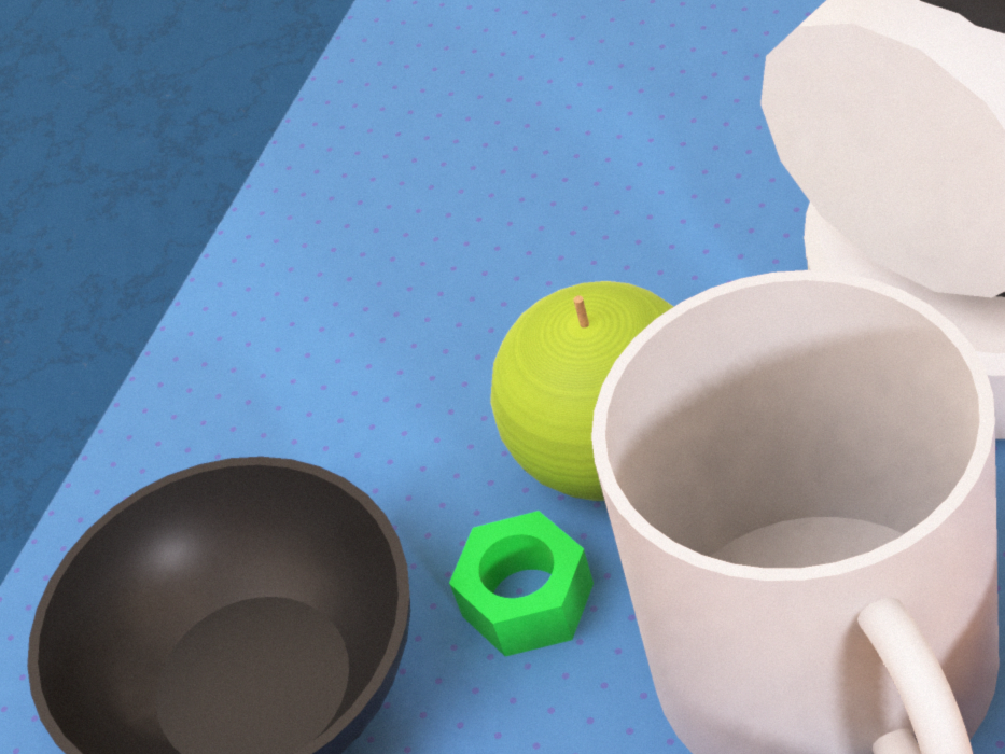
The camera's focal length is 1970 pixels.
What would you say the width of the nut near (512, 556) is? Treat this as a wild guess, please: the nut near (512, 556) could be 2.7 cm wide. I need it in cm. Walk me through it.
Distance from the camera: about 52.3 cm
Edge pixels: (456, 600), (588, 566)
Span in the image = sqrt((588 - 456)^2 + (600 - 566)^2) = 136 px
Real span = distance from the camera * span in the image / focal length = 52.3 * 136 / 1970 = 3.6 cm
